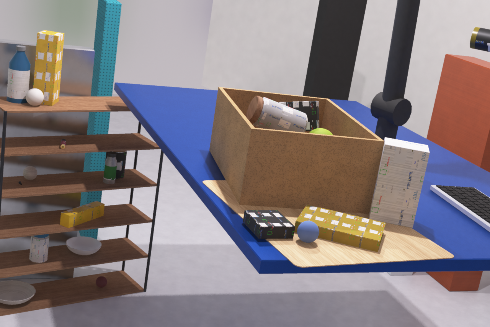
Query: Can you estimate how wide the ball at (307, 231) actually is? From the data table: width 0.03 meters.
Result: 0.03 meters
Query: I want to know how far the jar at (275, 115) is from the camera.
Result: 1.28 meters
